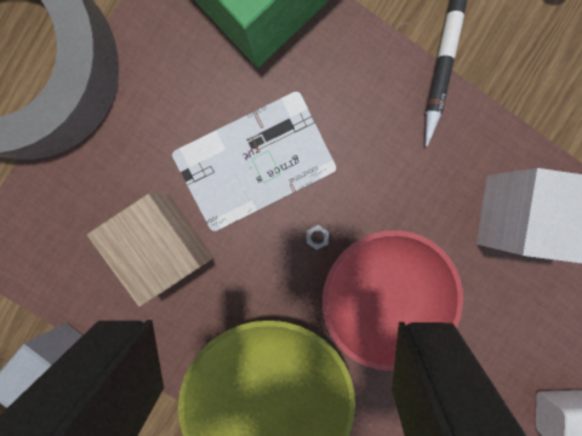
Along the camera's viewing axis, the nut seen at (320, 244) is 0.196 m out.
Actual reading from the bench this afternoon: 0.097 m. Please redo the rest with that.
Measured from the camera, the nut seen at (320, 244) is 0.097 m away.
